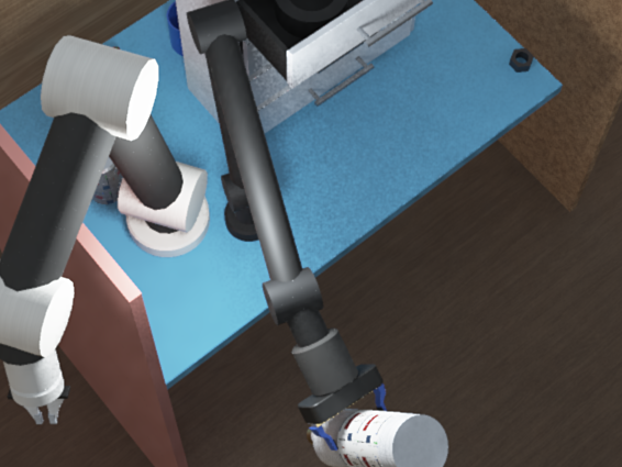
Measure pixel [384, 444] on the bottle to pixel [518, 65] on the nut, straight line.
0.92 metres
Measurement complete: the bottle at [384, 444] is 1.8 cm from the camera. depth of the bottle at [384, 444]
I think there's been a mix-up: it looks like 1.8 metres, not 1.8 cm.
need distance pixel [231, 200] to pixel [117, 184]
0.23 metres
